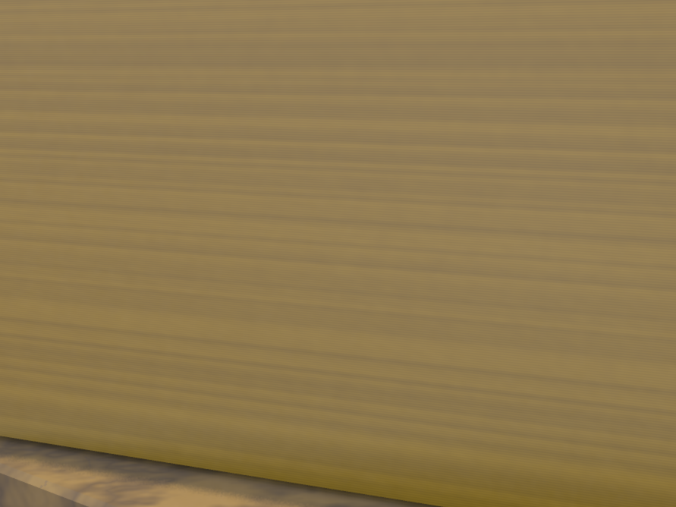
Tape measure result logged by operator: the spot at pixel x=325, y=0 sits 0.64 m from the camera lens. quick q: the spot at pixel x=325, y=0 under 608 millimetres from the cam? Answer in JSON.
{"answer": false}

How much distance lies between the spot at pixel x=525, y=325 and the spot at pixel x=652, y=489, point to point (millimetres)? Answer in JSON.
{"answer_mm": 57}

